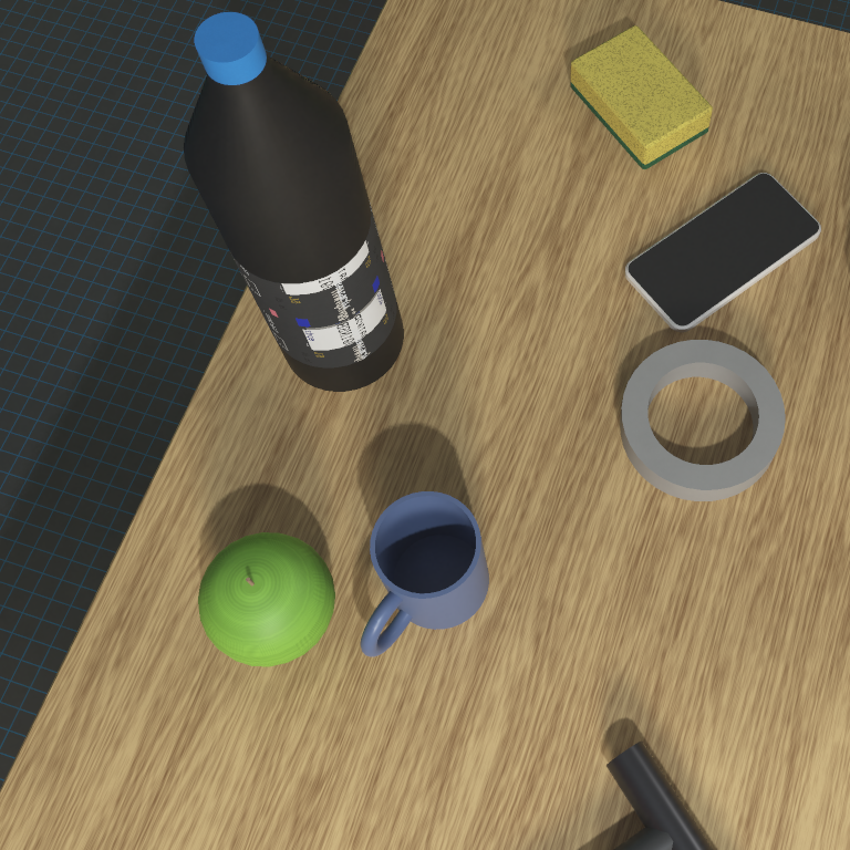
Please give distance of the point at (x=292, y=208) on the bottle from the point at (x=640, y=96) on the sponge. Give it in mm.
365mm.
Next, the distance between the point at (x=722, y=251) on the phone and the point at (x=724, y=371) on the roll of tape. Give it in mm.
103mm.
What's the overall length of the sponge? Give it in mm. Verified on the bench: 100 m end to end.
100 m can't be right. It looks like about 104mm.
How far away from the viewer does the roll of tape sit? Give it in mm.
783mm.
